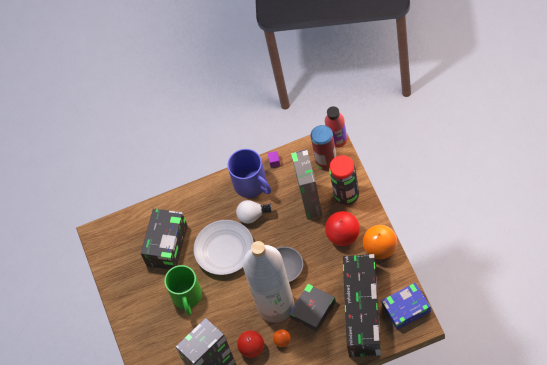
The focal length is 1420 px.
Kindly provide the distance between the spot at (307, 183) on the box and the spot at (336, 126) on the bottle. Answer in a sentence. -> Measured point to point, the spot at (307, 183) on the box and the spot at (336, 126) on the bottle are 22cm apart.
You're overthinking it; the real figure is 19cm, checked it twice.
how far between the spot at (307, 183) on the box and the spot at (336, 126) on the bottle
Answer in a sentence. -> The direct distance between the spot at (307, 183) on the box and the spot at (336, 126) on the bottle works out to 19cm.
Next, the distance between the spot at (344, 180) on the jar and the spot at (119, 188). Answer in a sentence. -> The distance from the spot at (344, 180) on the jar to the spot at (119, 188) is 111cm.
